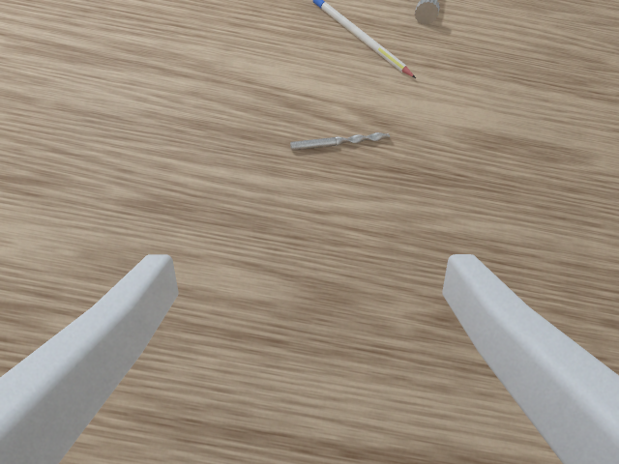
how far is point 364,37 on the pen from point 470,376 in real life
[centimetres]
roughly 31.7 cm
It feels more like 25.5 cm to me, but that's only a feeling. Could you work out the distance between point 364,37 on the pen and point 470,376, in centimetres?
Estimated: 31.7 cm.
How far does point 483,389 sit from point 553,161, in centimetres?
approx 21.4 cm
